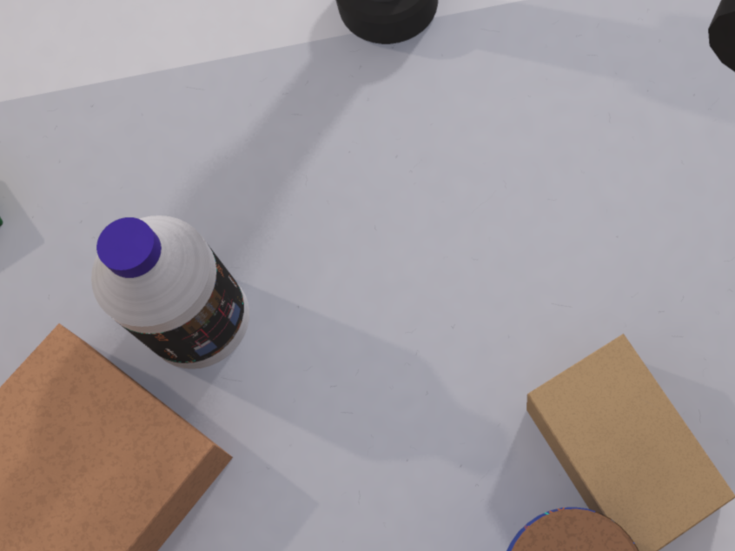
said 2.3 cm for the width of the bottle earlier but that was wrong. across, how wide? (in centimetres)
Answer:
around 6.4 cm
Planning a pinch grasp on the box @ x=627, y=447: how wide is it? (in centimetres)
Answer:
around 7.3 cm
